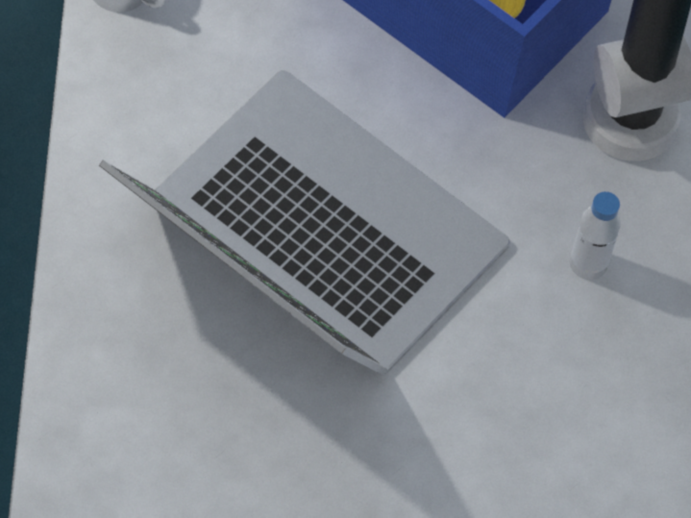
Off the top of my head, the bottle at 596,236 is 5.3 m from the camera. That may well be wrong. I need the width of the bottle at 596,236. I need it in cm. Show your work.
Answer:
Distance ≈ 437.4 cm
Edges: (577, 229), (615, 241)
Size in the image = √((615 - 577)² + (241 - 229)²) = 40 px
Focal length ≈ 3970 px
Real size = distance × size in the image / focal length = 437.4 × 40 / 3970 = 4.4 cm
